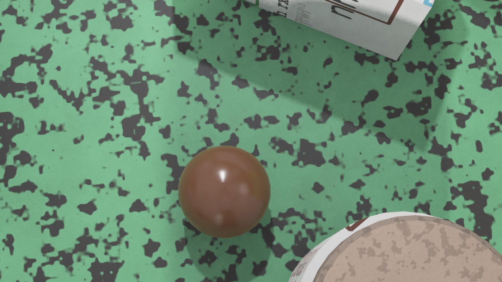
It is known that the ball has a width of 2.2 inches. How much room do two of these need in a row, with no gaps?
4.4 inches.
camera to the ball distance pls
15.9 inches.
